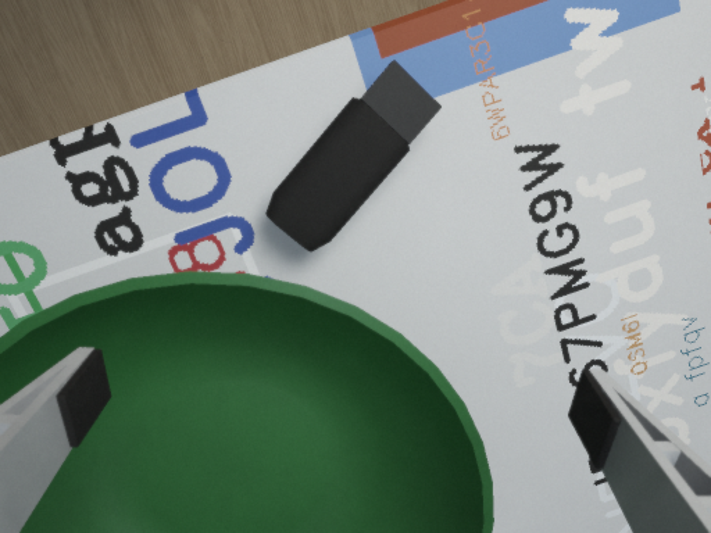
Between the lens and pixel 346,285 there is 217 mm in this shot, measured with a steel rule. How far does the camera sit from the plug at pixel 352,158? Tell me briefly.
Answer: 185 mm from the camera.
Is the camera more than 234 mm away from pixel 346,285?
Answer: No.
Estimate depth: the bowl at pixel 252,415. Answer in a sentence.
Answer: The depth is 223 mm.
